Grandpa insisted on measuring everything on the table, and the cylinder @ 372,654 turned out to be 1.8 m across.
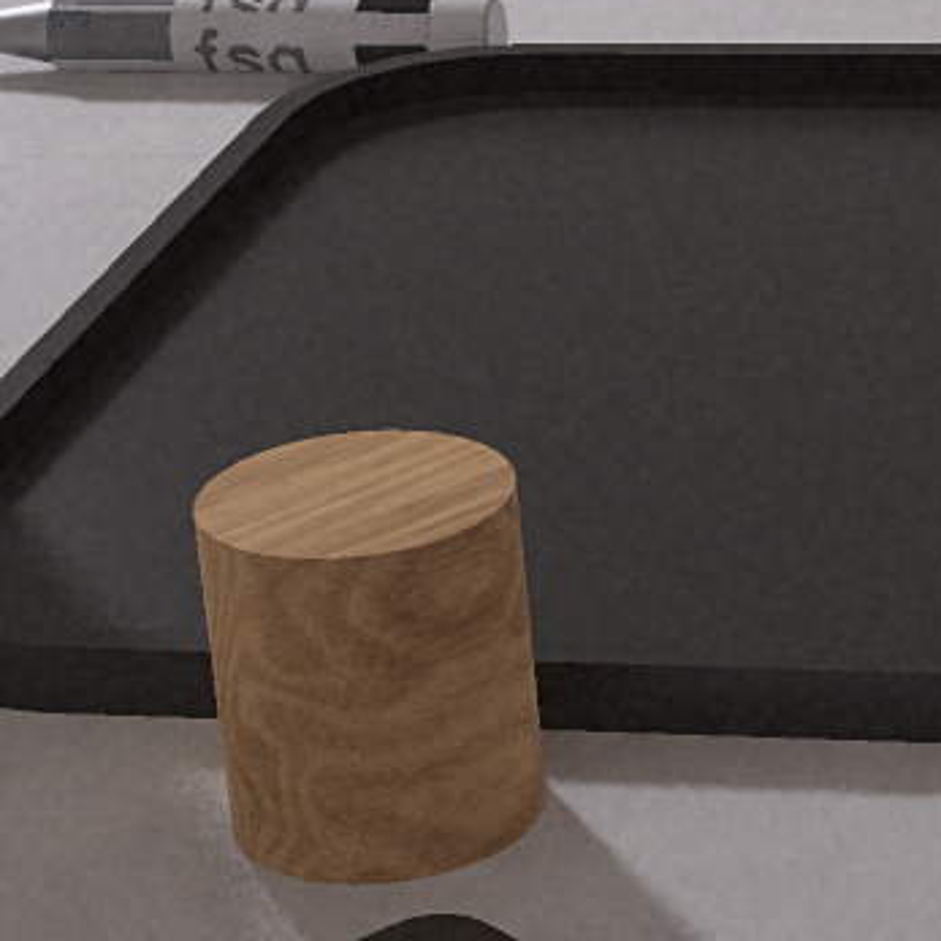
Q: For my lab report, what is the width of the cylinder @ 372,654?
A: I think there's been a mix-up: it looks like 1.8 inches, not 1.8 m.
